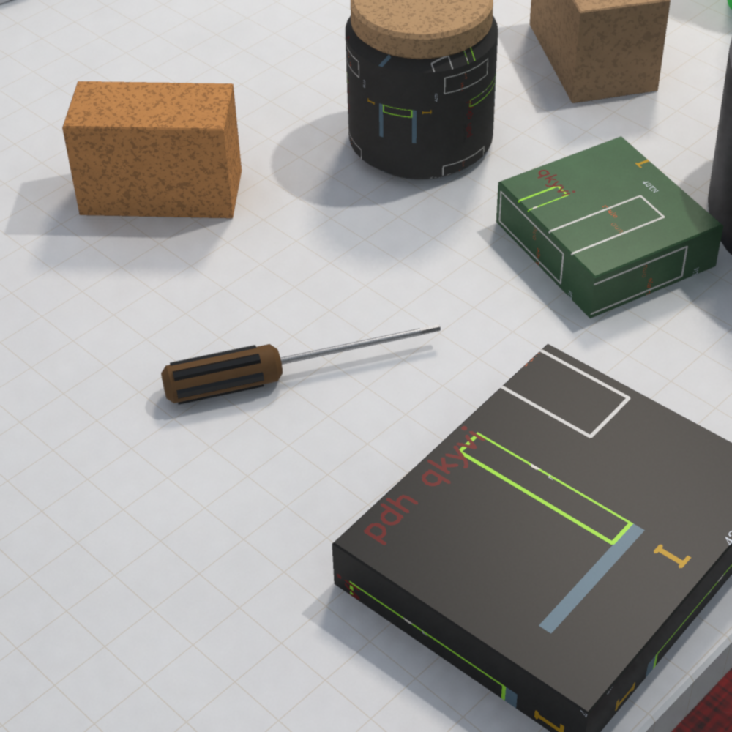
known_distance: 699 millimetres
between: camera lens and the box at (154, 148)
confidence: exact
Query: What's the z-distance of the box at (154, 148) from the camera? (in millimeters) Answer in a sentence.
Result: The depth of the box at (154, 148) is 699 millimetres.
